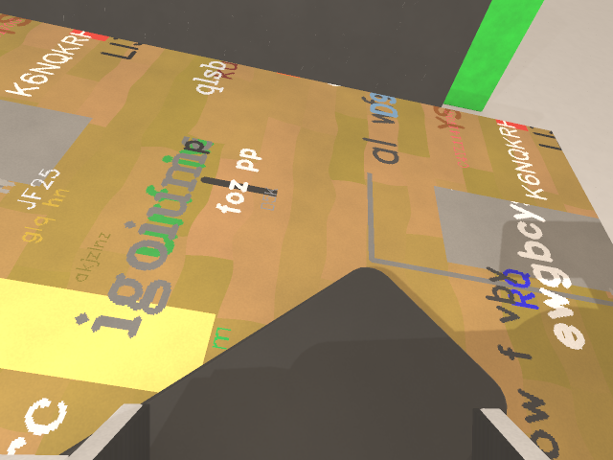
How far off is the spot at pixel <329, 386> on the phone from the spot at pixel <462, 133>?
209 millimeters
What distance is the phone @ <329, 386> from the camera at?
144 millimeters
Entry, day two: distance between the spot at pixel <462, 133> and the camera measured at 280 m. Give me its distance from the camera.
About 285 millimeters, going by the photo. Is 280 m a typo?
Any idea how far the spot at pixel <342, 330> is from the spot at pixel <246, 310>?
39 millimeters
